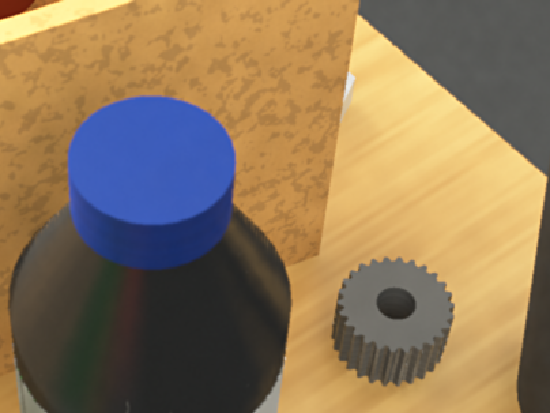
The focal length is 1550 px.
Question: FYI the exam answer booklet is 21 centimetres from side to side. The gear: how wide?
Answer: About 3 centimetres

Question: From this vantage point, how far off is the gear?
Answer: About 40.4 centimetres

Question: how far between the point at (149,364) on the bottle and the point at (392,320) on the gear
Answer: About 13.1 centimetres

